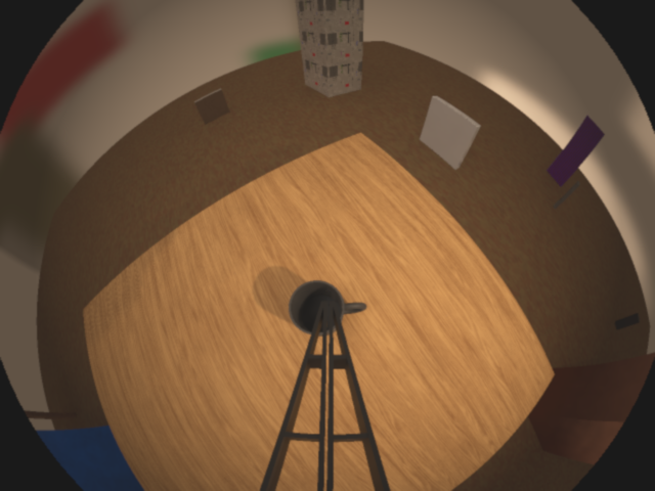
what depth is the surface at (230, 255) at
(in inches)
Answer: 17 inches.
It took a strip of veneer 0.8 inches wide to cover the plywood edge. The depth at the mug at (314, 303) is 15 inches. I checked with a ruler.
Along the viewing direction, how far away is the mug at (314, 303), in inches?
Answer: 15 inches.
